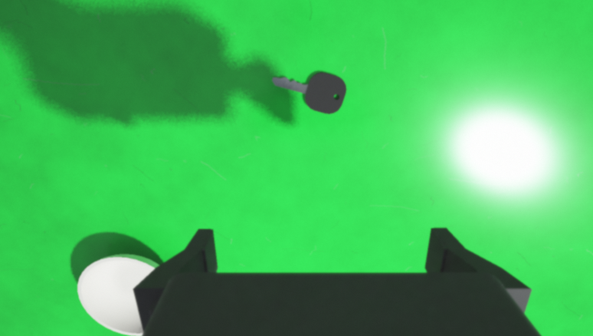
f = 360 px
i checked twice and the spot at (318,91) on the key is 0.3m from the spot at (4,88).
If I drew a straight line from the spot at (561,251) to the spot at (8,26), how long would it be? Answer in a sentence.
The segment joining the spot at (561,251) and the spot at (8,26) has a length of 0.595m.
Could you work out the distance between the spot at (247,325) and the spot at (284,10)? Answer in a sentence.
Between the spot at (247,325) and the spot at (284,10), the distance is 0.264m.
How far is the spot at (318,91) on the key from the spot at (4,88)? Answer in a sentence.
Between the spot at (318,91) on the key and the spot at (4,88), the distance is 0.3m.
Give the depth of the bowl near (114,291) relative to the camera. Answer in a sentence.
The camera depth at the bowl near (114,291) is 0.423m.
